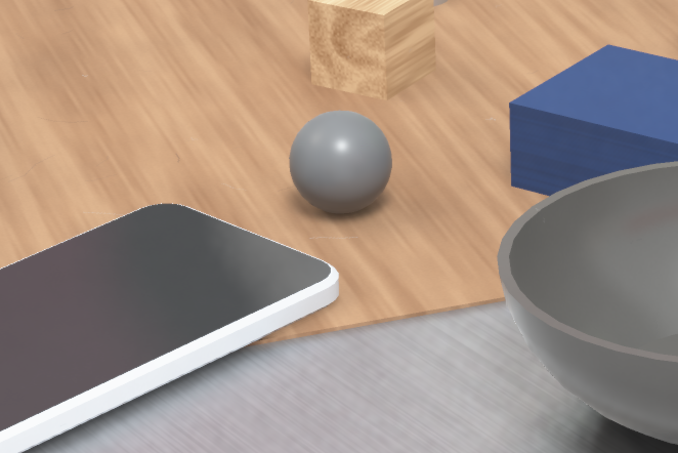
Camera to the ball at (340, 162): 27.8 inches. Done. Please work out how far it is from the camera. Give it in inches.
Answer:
27.8 inches
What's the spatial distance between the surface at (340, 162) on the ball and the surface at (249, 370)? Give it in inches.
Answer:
2.7 inches
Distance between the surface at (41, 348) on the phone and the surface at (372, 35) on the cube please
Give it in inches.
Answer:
6 inches
